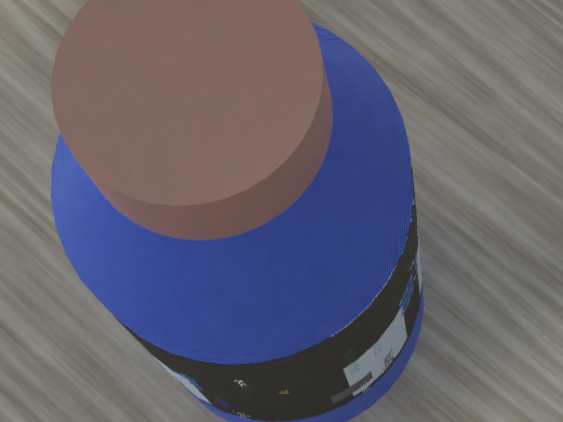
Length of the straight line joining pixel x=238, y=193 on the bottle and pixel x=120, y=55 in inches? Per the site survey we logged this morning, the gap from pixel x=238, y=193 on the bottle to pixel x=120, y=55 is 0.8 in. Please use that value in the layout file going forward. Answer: 0.8 in
